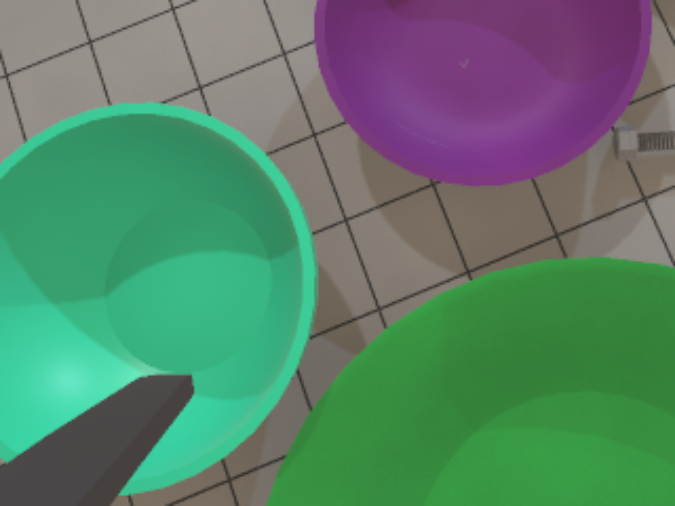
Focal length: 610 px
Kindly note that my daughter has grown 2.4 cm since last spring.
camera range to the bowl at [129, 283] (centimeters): 20.8
